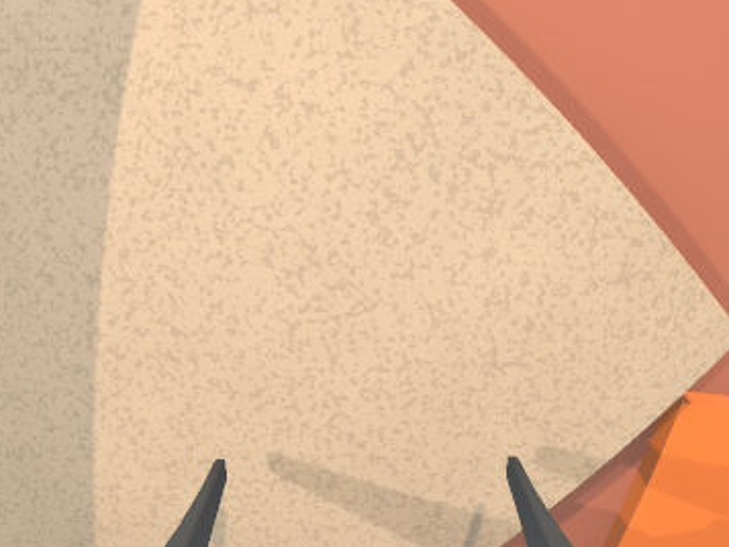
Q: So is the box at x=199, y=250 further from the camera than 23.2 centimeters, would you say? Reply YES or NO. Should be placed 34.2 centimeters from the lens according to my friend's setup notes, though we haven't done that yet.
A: NO
